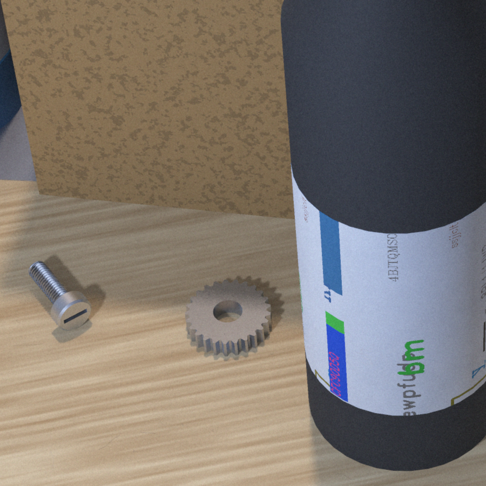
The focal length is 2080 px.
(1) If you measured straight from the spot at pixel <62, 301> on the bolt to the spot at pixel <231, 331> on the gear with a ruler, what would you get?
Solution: about 0.083 m
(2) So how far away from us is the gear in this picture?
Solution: about 0.992 m
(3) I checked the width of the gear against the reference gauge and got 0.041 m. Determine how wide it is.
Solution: 0.041 m
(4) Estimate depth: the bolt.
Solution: about 1.006 m
